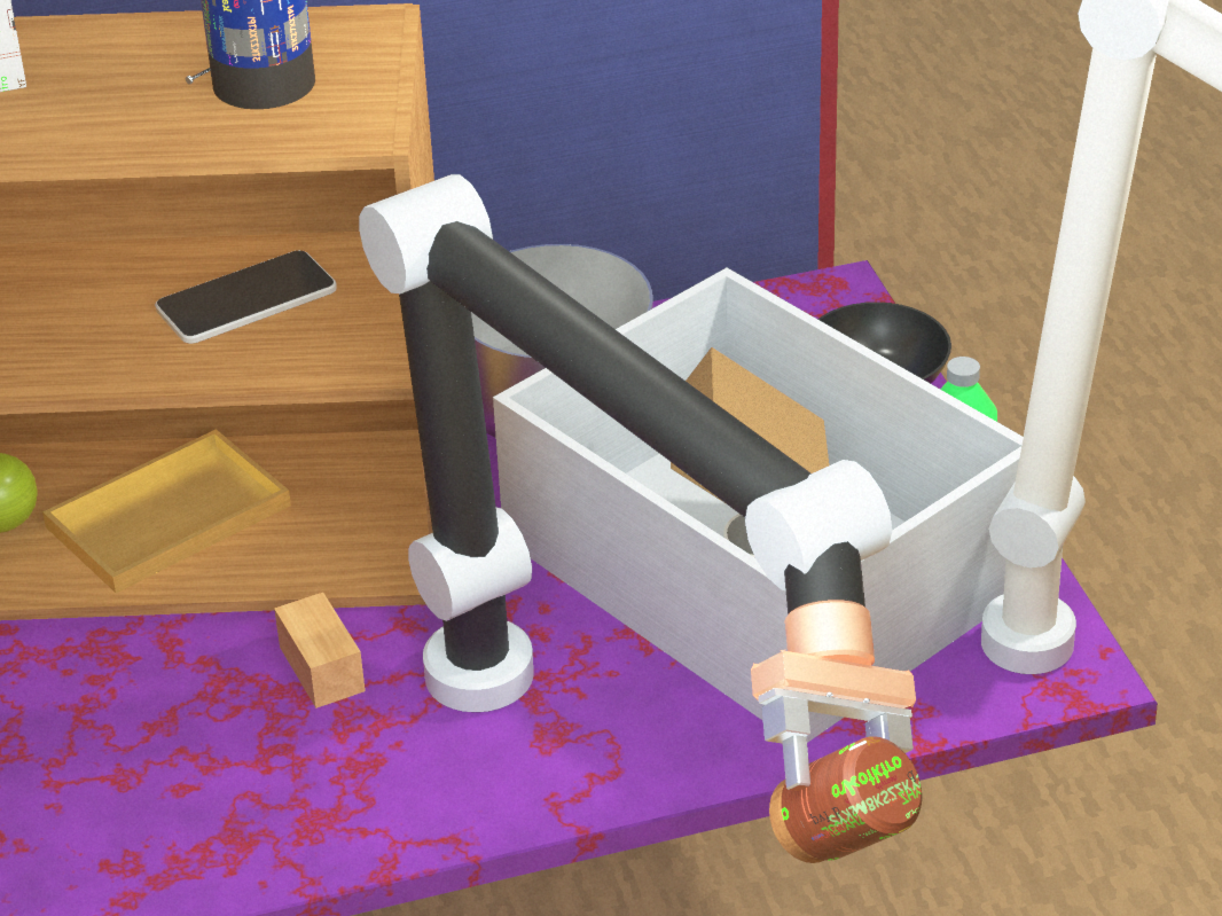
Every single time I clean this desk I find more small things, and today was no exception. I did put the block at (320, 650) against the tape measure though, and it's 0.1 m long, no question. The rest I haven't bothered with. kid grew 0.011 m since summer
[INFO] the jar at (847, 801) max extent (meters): 0.1
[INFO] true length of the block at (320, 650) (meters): 0.1
